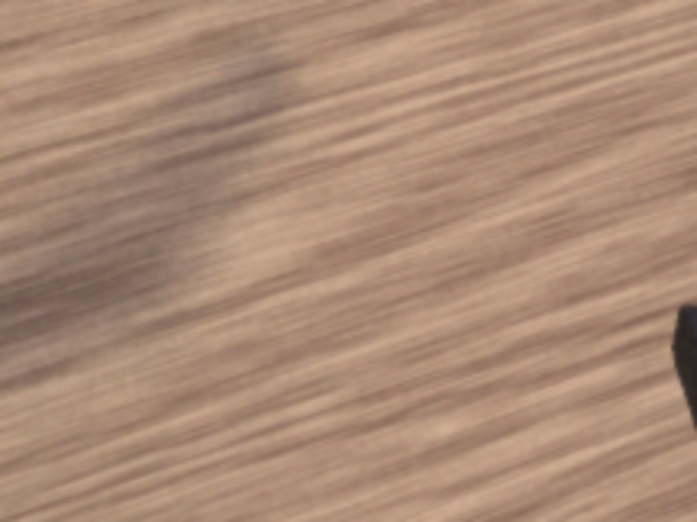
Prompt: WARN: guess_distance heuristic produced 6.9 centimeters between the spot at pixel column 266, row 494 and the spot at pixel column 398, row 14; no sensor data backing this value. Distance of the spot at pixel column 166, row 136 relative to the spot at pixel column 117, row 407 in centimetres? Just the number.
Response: 4.9

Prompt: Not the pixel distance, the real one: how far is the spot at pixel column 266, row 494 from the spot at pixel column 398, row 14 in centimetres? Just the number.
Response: 9.3

